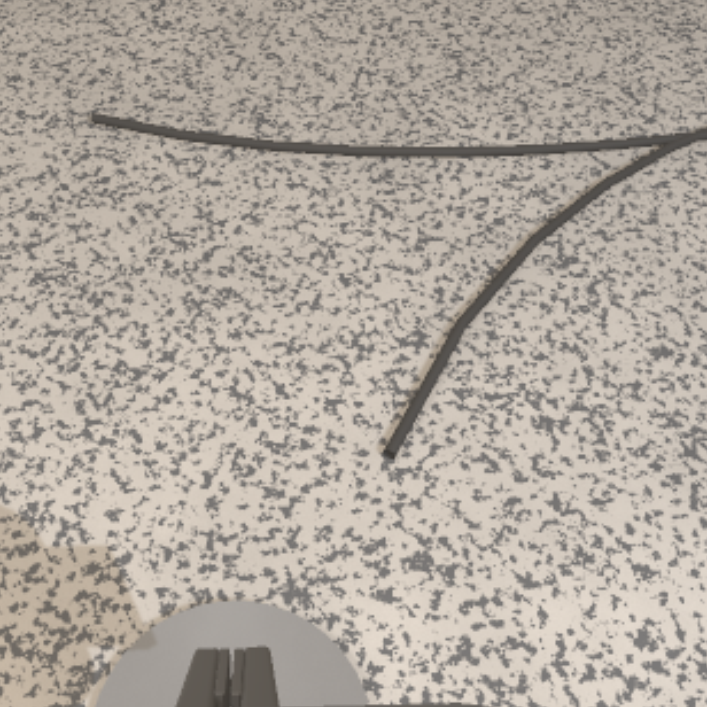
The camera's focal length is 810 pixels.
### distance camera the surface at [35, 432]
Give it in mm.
299 mm

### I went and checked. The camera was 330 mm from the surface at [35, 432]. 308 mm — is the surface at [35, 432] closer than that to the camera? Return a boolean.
false

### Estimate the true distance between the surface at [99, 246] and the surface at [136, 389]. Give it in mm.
97 mm

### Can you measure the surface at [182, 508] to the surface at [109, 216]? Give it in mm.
185 mm

